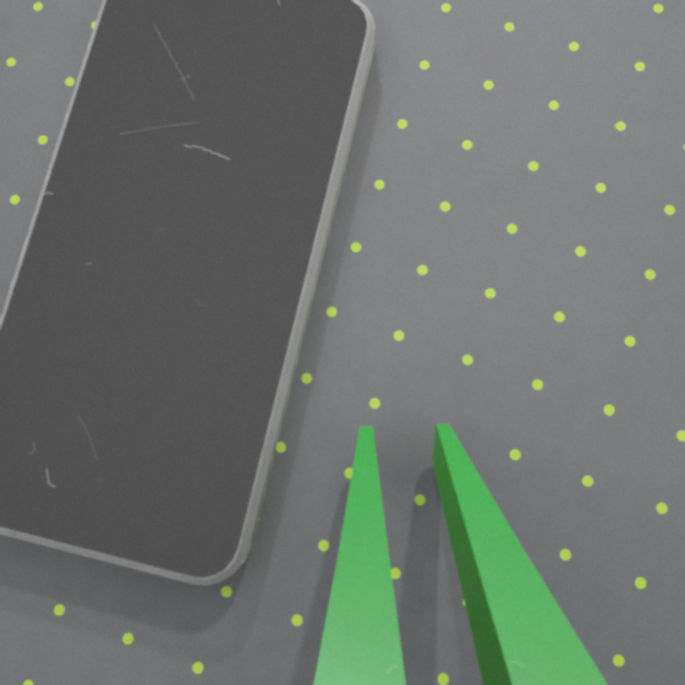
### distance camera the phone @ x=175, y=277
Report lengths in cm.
13.2 cm

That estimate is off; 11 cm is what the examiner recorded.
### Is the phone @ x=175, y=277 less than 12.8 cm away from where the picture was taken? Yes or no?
yes

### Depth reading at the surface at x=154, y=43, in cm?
11.7 cm

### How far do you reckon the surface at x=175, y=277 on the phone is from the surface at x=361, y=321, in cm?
3.6 cm

